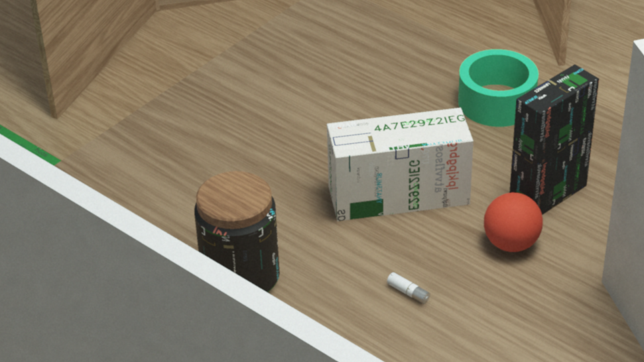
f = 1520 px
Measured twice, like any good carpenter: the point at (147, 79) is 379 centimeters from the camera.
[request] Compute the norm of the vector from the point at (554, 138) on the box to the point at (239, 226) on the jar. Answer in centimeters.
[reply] The distance from the point at (554, 138) on the box to the point at (239, 226) on the jar is 46 cm.
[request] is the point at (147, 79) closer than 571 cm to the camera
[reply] Yes
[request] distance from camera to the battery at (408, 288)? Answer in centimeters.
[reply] The distance from the camera to the battery at (408, 288) is 202 cm.
